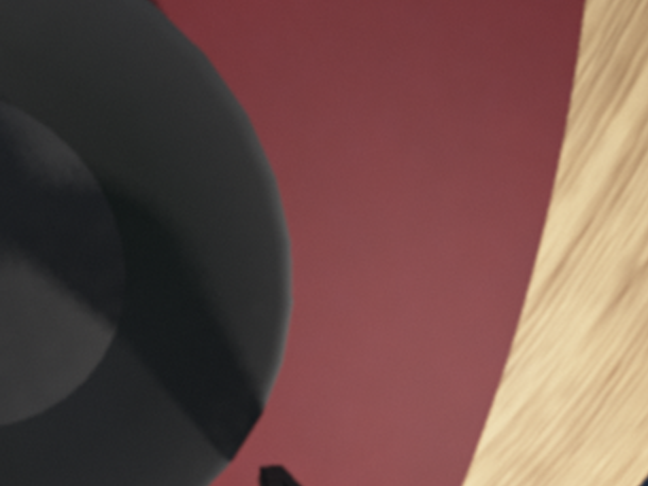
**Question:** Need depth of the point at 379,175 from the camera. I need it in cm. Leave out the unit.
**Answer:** 15.2

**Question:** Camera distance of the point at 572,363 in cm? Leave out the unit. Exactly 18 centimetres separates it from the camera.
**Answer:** 18

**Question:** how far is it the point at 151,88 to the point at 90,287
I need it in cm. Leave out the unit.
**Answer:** 4.5

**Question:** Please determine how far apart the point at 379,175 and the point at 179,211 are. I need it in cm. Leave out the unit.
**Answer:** 4.3

